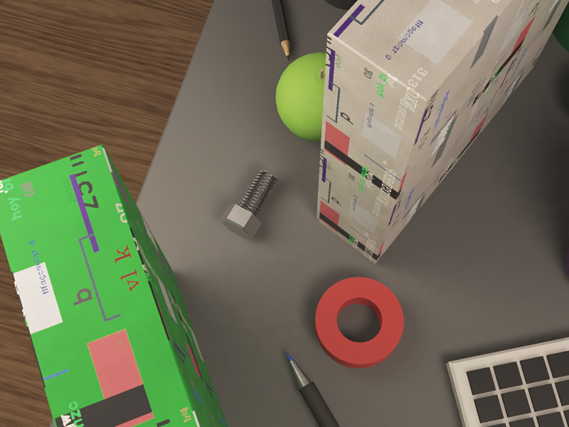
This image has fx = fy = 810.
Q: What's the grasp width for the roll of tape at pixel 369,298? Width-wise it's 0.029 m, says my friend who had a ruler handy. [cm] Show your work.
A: Physical size ≈ 2.9 cm (from the question)
Answer: 2.9 cm
